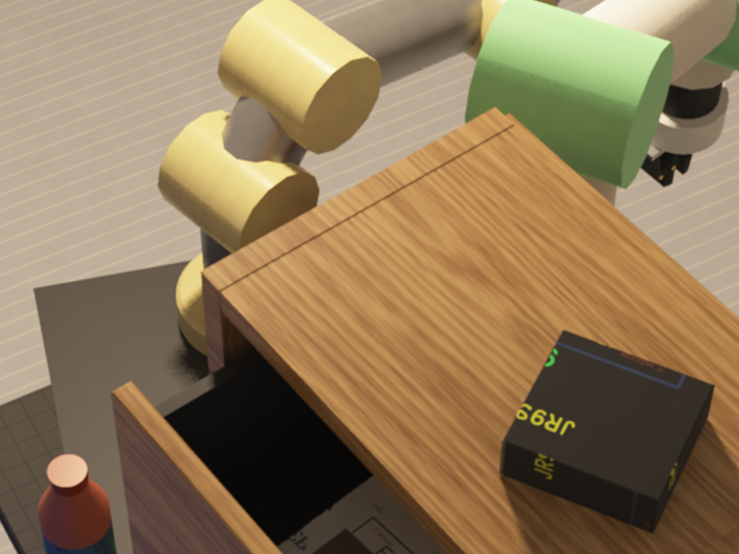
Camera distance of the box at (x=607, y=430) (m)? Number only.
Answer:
1.01
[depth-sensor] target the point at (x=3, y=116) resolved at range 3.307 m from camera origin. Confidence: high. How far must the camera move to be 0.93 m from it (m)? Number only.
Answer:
2.377
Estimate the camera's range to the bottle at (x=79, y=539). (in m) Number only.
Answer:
1.685
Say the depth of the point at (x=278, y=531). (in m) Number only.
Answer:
1.202
